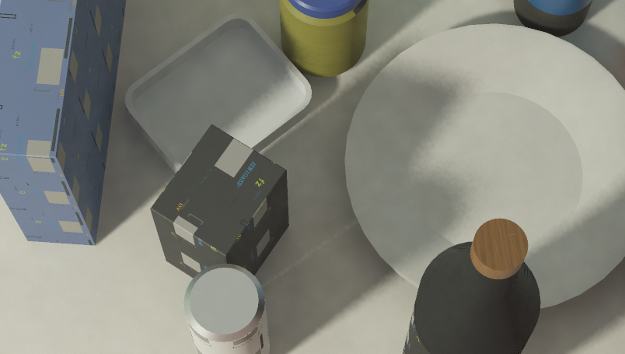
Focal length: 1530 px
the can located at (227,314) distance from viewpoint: 99.7 cm
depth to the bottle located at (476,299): 89.4 cm
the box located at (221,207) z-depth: 103.3 cm
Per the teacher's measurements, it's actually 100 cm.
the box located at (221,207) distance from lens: 100 cm
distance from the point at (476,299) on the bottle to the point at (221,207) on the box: 20.9 cm
